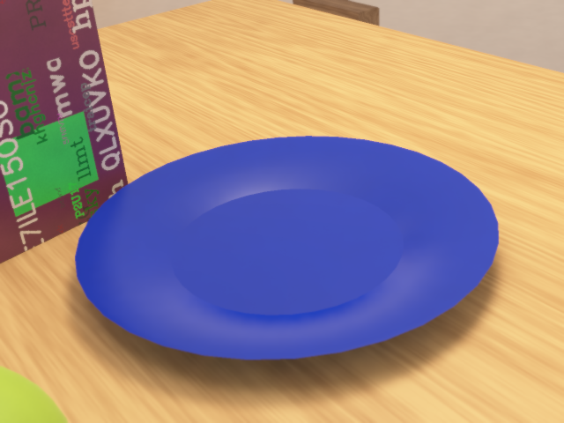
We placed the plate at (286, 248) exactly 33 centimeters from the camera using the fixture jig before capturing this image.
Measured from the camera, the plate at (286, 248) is 33 centimeters away.
